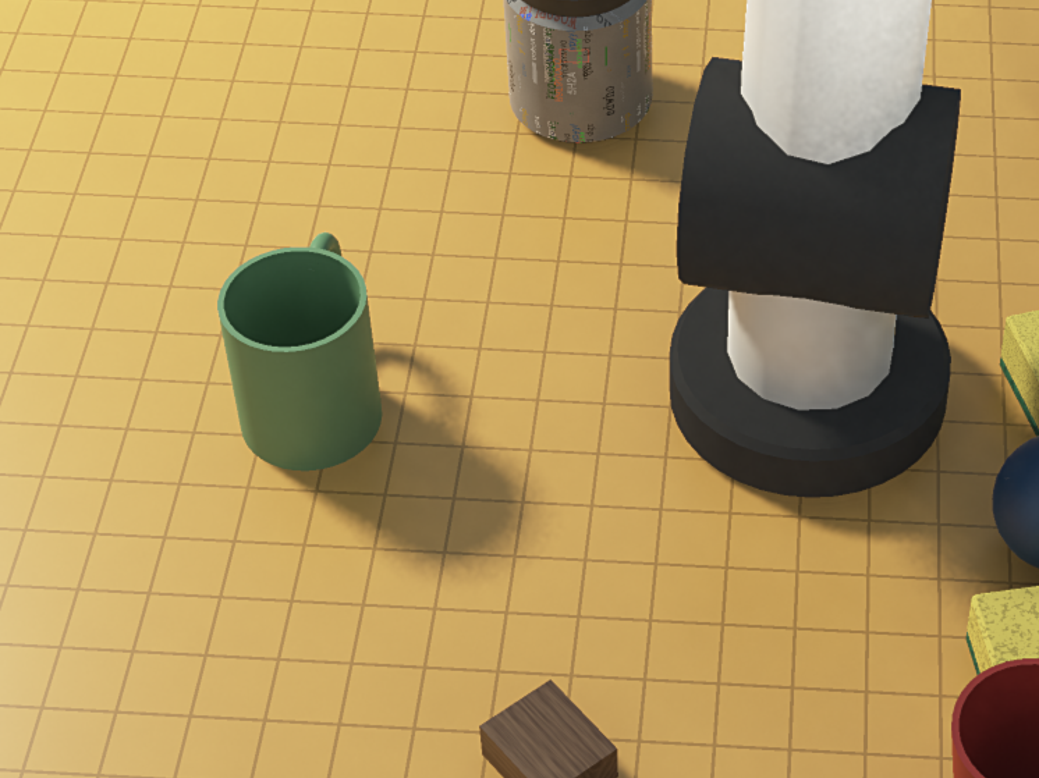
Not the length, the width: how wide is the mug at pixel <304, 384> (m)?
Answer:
0.069 m
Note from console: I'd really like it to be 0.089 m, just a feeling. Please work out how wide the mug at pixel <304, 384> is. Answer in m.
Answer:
0.069 m
